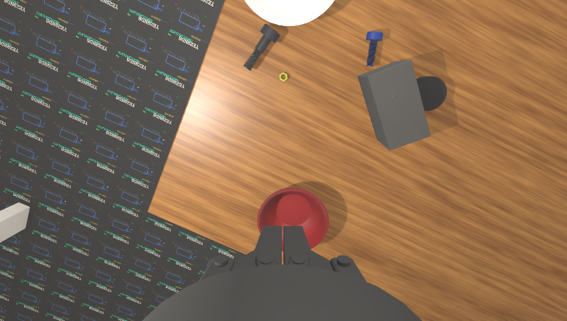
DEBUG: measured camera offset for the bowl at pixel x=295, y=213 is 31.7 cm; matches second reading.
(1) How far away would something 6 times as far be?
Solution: 190.2 cm
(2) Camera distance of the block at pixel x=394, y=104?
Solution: Roughly 23.8 cm
